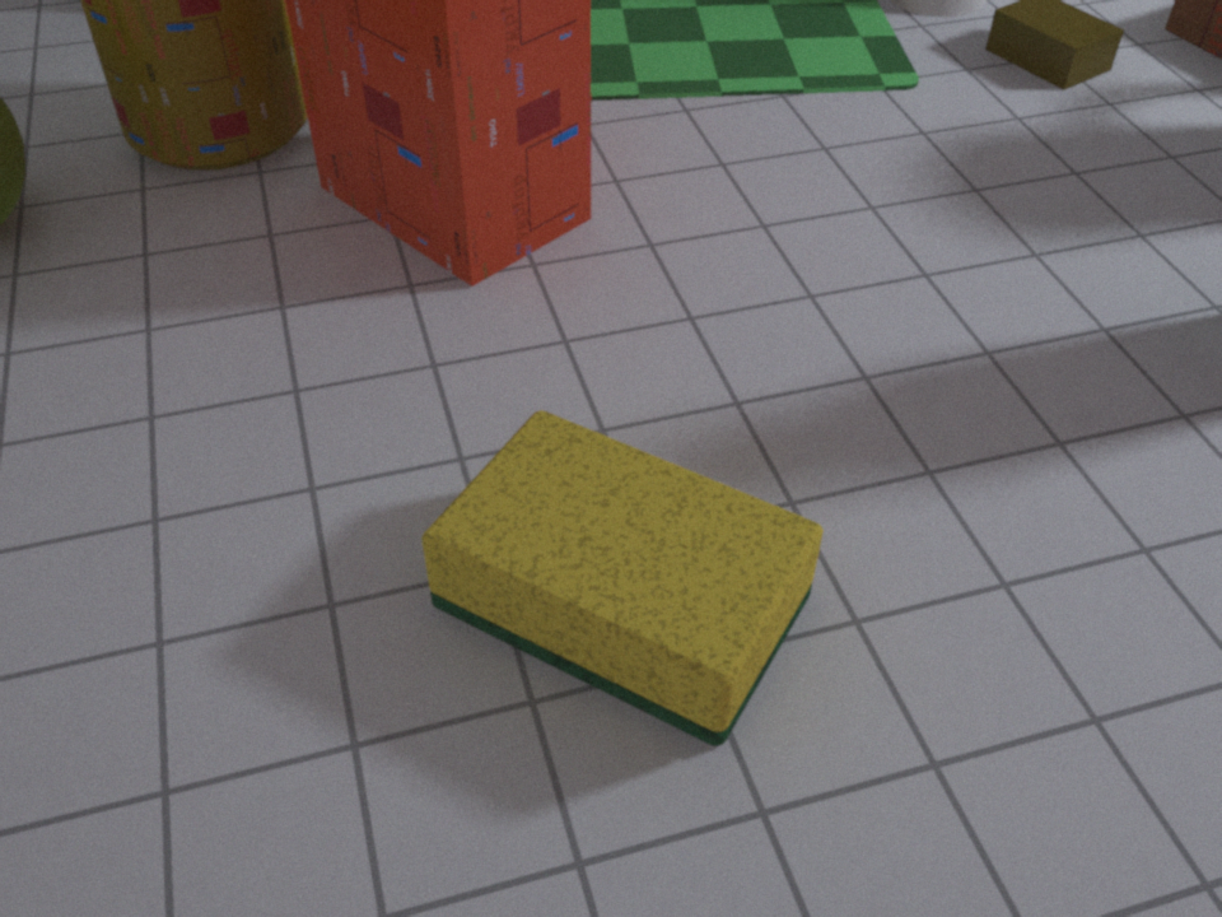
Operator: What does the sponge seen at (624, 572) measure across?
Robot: approx. 65 mm
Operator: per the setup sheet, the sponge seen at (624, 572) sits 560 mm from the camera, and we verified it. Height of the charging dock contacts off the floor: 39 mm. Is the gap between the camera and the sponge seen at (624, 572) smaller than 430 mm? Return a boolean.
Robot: false
